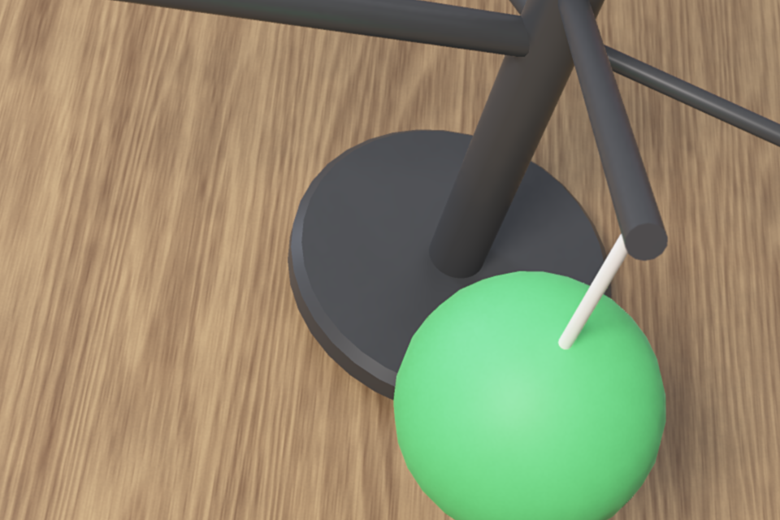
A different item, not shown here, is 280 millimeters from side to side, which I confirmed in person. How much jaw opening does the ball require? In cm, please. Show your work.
Distance from the camera: about 32.3 cm
Opposite edges: (433, 311), (626, 503)
Apparent size = sqrt((626 - 433)^2 + (503 - 311)^2) = 272 px
Focal length: about 1440 px
True size = distance from the camera * apparent size / focal length = 32.3 * 272 / 1440 = 6.1 cm
